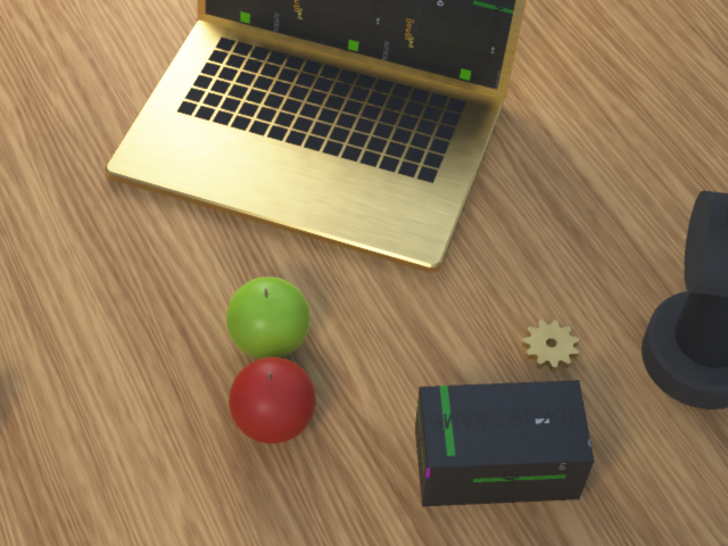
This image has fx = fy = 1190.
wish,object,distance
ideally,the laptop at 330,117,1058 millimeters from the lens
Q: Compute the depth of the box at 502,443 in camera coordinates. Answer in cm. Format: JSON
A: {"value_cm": 89.5}
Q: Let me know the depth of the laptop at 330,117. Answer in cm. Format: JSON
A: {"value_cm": 116.1}
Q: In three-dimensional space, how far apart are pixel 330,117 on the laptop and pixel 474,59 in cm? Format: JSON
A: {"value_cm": 15.3}
